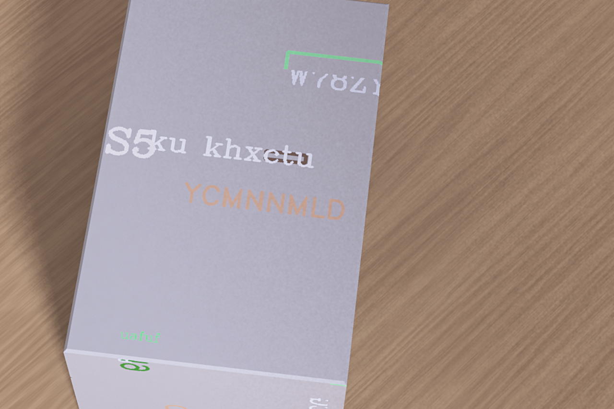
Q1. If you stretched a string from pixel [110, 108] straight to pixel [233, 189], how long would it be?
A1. 4.3 cm

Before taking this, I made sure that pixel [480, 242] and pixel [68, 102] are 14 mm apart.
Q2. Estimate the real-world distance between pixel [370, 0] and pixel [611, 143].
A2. 9.2 cm

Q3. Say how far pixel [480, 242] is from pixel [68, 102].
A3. Roughly 13.8 cm. The 14 mm figure must have the wrong number or unit.

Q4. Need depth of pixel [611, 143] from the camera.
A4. 56.7 cm

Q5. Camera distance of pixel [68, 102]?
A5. 56.8 cm

